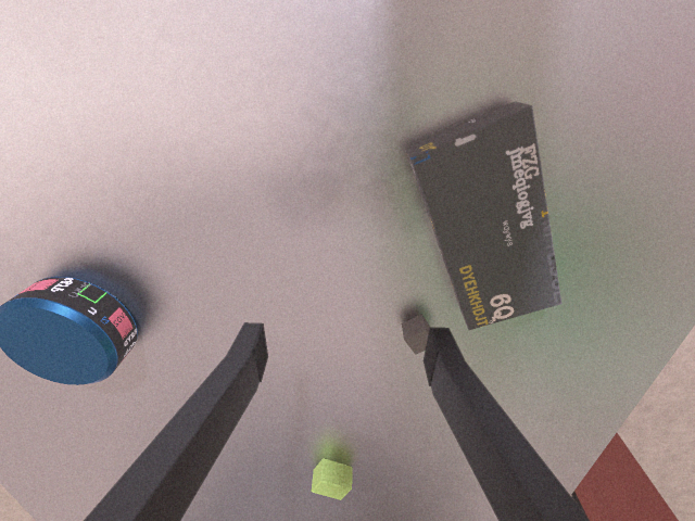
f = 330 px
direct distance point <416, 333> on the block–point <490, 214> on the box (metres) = 0.1
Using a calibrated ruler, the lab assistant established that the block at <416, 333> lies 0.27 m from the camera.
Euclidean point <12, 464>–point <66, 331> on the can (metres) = 0.35
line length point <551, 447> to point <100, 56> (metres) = 0.53
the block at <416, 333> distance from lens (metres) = 0.27
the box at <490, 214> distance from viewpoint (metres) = 0.21
